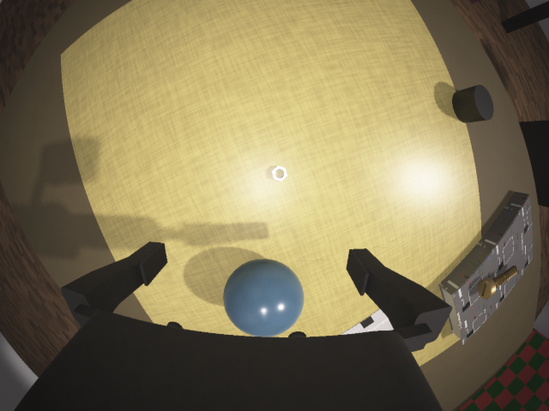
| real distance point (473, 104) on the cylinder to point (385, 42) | 96 millimeters. |
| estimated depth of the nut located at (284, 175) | 159 millimeters. |
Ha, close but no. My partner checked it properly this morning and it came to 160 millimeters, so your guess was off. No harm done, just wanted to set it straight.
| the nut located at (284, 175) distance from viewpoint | 160 millimeters. |
